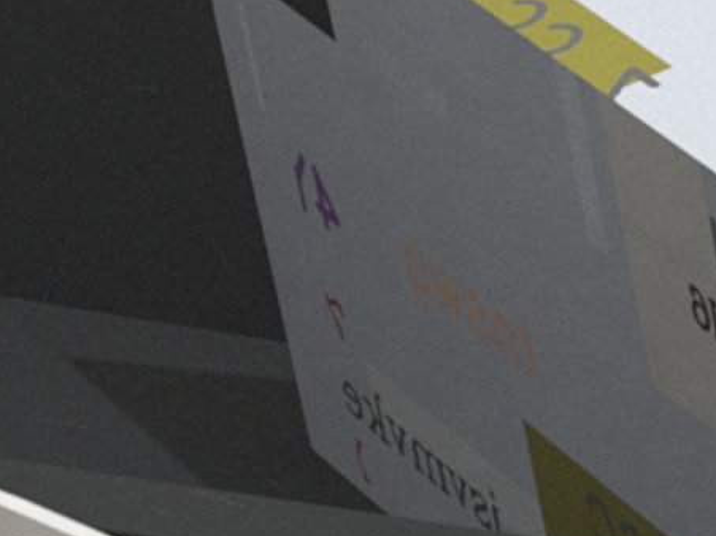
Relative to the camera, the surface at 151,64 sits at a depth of 82 centimetres.
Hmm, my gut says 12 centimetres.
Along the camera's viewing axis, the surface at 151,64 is 82 centimetres out.
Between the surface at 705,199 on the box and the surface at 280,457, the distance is 15 centimetres.
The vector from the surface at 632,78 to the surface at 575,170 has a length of 2 centimetres.
